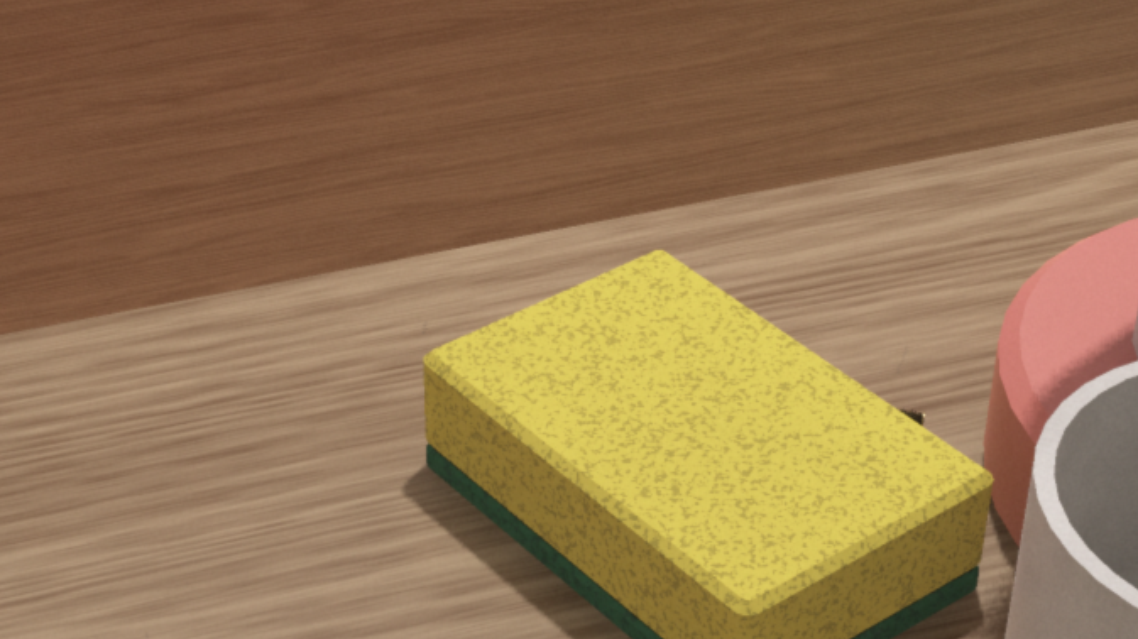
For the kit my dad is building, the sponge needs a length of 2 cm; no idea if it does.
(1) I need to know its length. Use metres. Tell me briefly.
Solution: Roughly 0.107 metres at its longest.
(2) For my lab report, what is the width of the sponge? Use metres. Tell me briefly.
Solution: 0.073 metres
